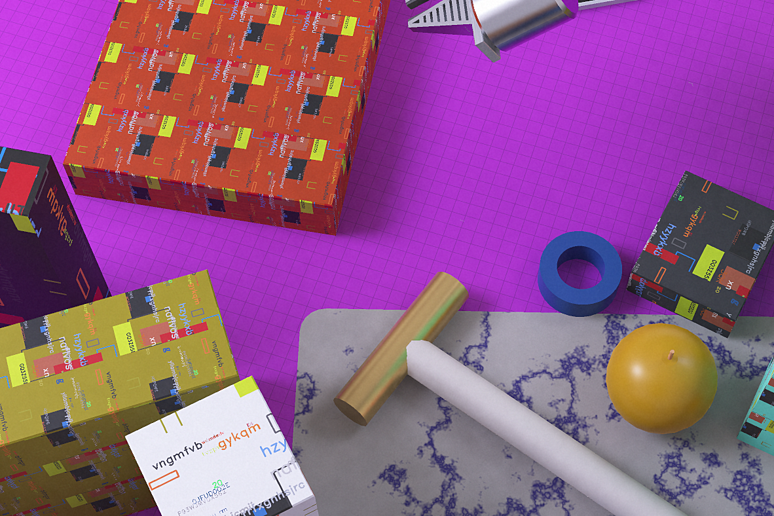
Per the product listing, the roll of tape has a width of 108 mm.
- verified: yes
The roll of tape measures 108 mm across.
